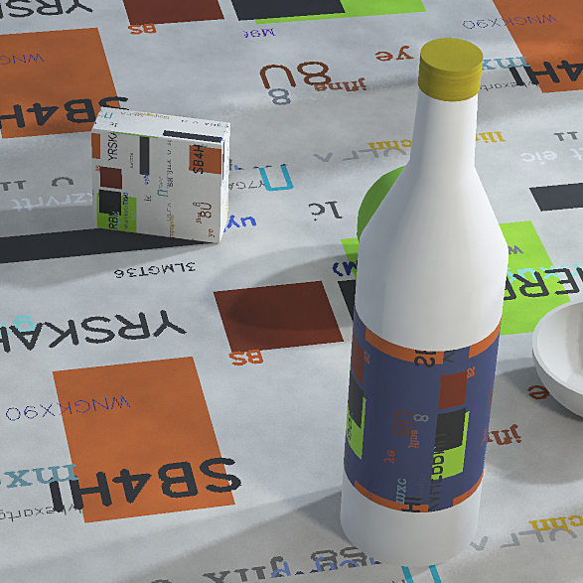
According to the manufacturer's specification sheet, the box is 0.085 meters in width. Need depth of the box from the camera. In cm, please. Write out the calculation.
True size = 8.5 cm (your figure)
Edge pixels: (93, 166), (228, 183)
Size in the image = sqrt((228 - 93)**2 + (183 - 166)**2) = 136 px
Focal length ~ 2360 px
Distance from the camera = focal length * true size / size in the image = 2360 * 8.5 / 136 = 147.5 cm
